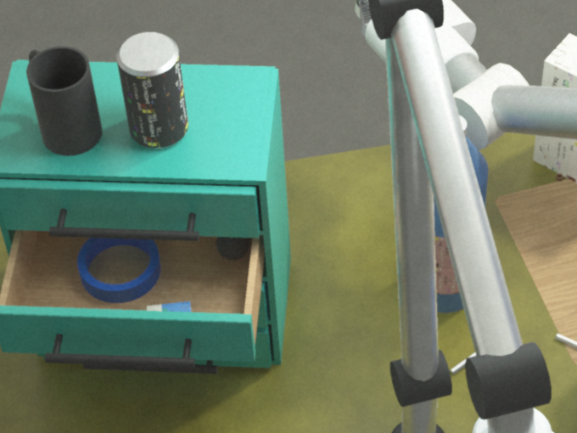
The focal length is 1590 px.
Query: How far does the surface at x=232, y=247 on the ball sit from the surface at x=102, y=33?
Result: Approximately 1.52m.
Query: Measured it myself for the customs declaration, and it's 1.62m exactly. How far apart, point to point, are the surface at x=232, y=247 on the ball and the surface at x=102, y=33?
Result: 1.62m.
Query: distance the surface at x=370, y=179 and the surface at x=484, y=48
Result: Approximately 1.16m.
